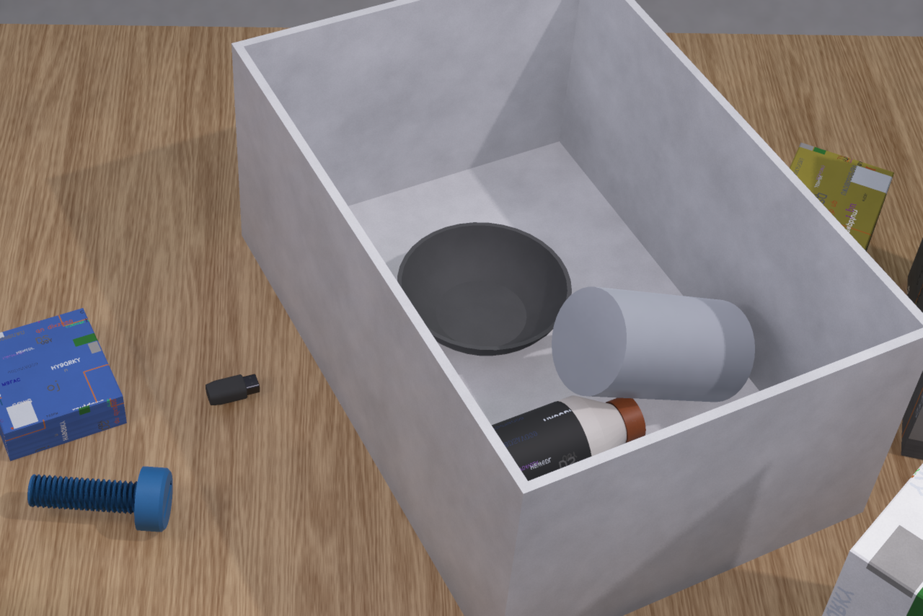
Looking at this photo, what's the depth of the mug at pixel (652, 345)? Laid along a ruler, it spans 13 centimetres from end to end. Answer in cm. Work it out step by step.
Physical size ≈ 13.0 cm (given)
Edges: (551, 339), (754, 349)
Size in the image = √((754 − 551)² + (349 − 339)²) = 203 px
Focal length ≈ 1620 px
Depth = focal length × physical size / size in the image = 1620 × 13.0 / 203 = 103.7 cm
